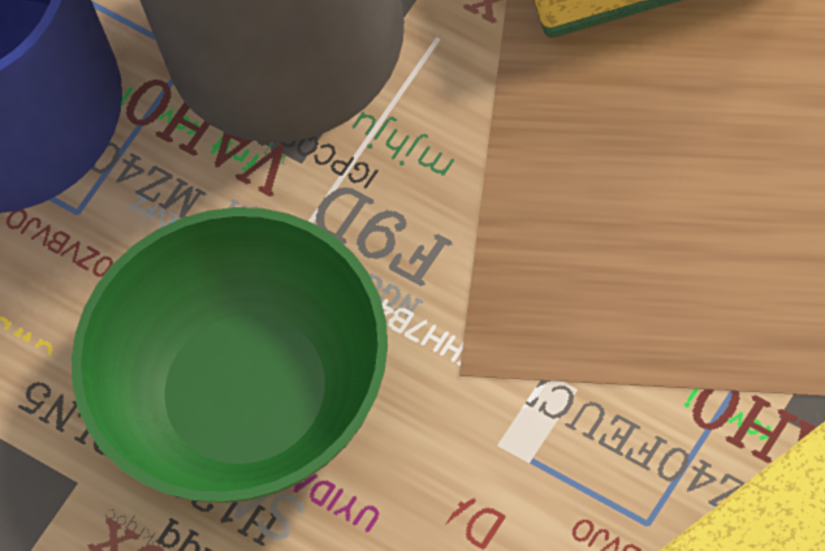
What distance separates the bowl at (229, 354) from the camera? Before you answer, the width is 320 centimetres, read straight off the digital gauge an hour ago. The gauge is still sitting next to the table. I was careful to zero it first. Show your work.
320 centimetres can't be right, so I'll go by the picture.
Physical size ≈ 9.3 cm
Endpoints: (72, 354), (385, 354)
Size in pixels = 385 - 72 = 313 px
Focal length ≈ 4570 px
Distance = focal length × physical size / size in pixels = 4570 × 9.3 / 313 = 135.8 cm
